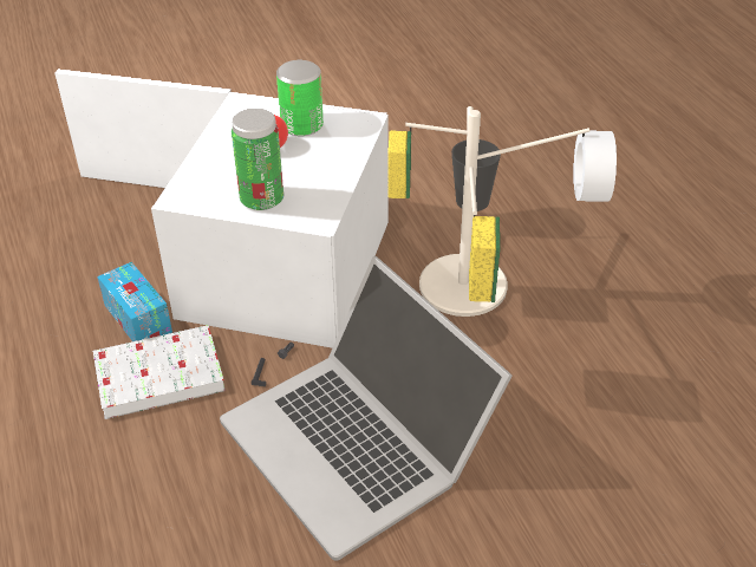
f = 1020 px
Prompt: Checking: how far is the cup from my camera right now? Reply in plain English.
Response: Depth: 183 centimeters.

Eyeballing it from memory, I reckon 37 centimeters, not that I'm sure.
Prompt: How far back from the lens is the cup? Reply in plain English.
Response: The cup sits about 183 centimeters away.

